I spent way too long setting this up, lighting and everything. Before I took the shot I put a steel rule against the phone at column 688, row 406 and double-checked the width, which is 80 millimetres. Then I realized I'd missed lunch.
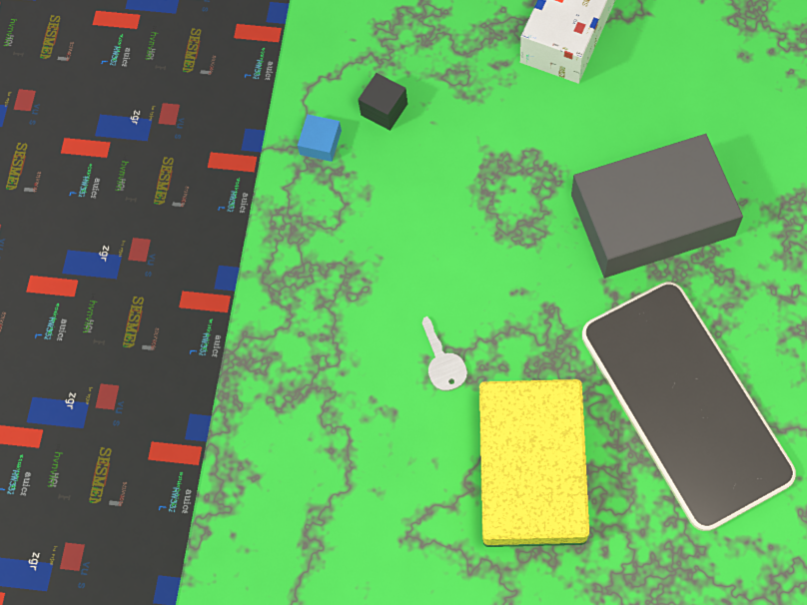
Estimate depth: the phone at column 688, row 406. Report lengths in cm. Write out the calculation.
Physical size: about 8.0 cm (from the question)
Opposite edges: (638, 434), (736, 375)
Size in the image = sqrt((736 - 638)^2 + (434 - 375)^2) = 114 px
Focal length: about 1430 px
Depth = focal length * physical size / size in the image = 1430 * 8.0 / 114 = 100.4 cm
